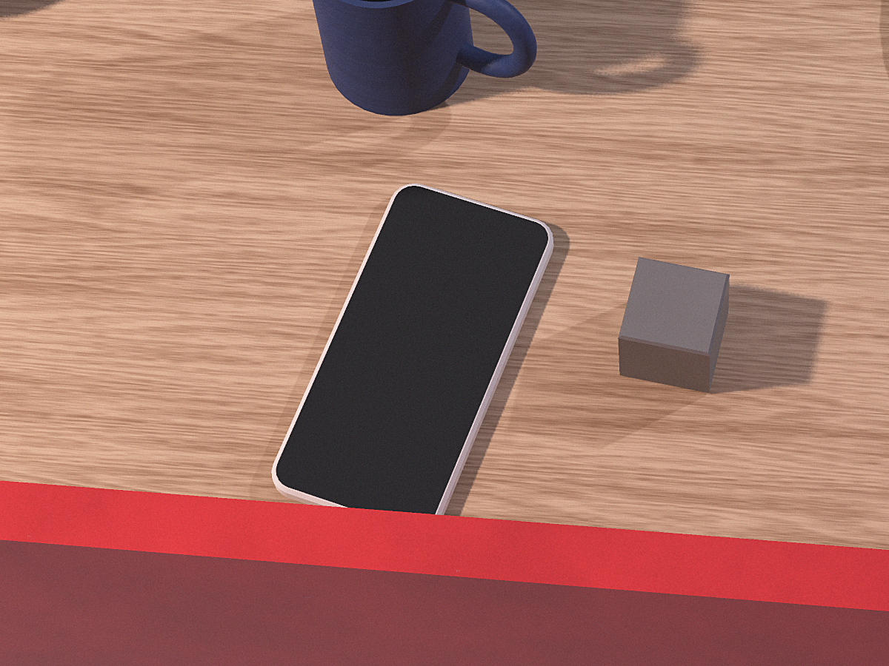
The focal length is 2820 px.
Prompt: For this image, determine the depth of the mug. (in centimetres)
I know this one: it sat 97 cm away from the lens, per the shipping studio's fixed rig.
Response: 97 centimetres

